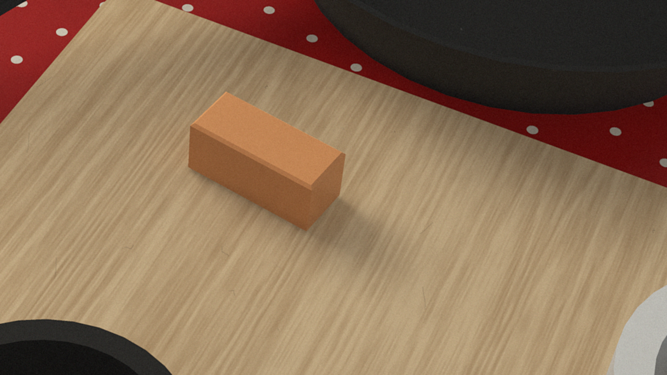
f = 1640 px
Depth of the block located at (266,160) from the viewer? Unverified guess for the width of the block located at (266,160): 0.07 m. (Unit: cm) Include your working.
True size ≈ 3.0 cm
Edge pixels: (244, 197), (285, 122)
Size in the image = √((285 − 244)² + (197 − 122)²) = 85 px
Depth = focal length × true size / size in the image = 1640 × 3.0 / 85 = 57.9 cm
